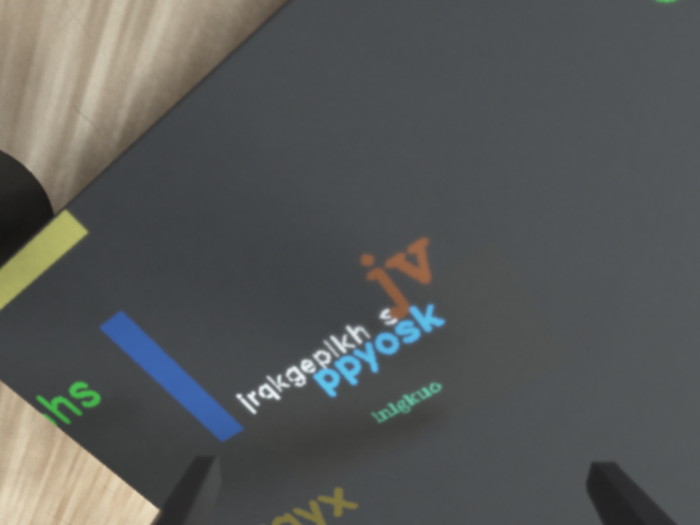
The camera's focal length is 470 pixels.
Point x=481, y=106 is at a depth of 3.4 inches.
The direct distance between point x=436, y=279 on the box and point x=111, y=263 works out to 2.8 inches.
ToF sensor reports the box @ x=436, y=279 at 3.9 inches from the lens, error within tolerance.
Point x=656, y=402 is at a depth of 4.2 inches.
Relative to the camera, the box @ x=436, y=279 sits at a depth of 3.9 inches.
